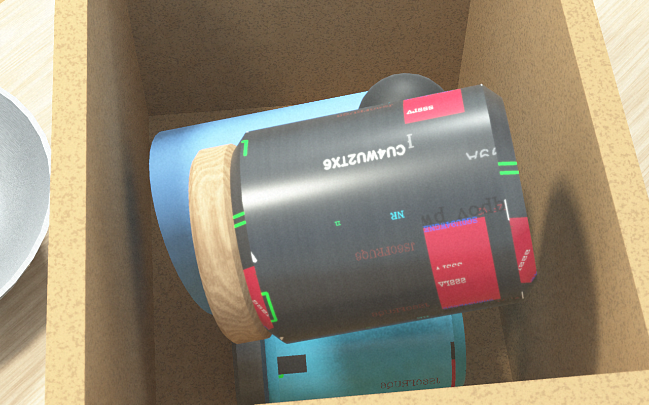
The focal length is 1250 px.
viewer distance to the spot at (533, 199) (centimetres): 54.2
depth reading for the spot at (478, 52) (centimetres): 64.2
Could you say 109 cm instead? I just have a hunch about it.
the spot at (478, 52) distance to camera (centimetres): 64.2
